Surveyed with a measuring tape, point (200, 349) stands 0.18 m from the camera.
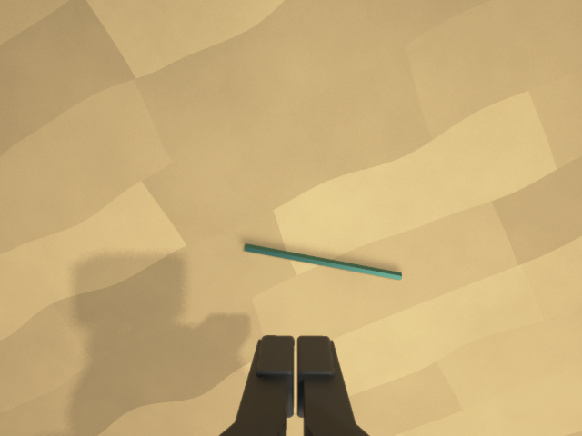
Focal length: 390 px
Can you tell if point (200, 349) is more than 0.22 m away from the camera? nope
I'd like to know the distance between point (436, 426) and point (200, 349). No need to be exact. It comes to 0.12 m.
